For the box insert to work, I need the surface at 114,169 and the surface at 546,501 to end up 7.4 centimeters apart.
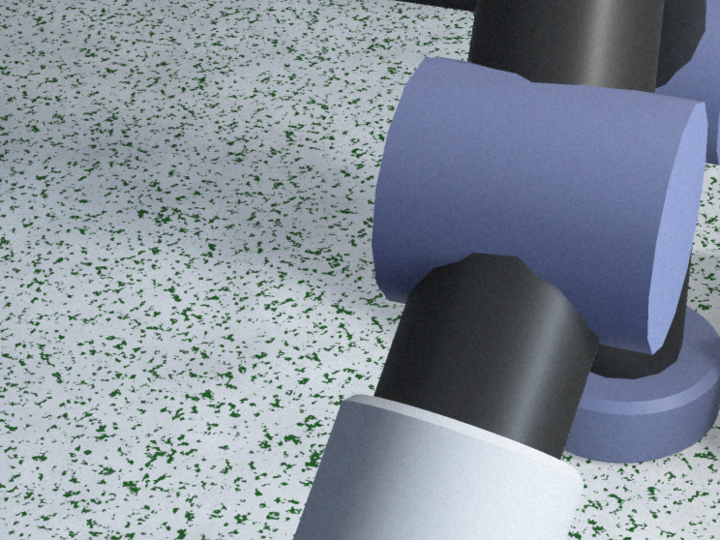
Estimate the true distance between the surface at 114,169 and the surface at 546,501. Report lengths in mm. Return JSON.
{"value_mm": 591}
